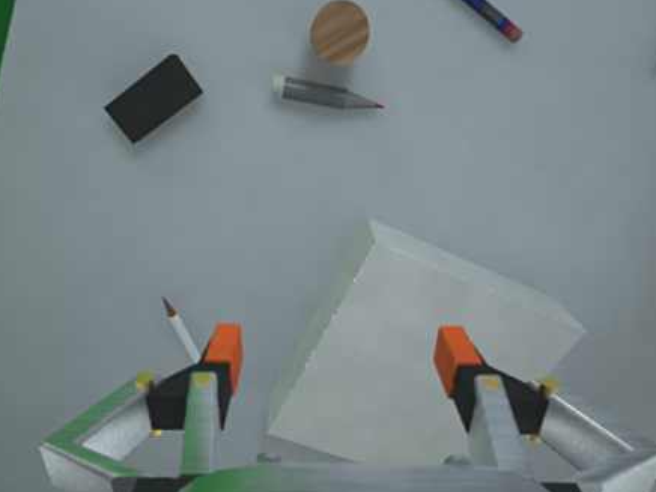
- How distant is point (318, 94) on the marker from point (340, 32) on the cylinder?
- My estimate is 5.9 cm.
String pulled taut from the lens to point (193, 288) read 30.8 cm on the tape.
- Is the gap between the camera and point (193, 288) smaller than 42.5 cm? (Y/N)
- Y
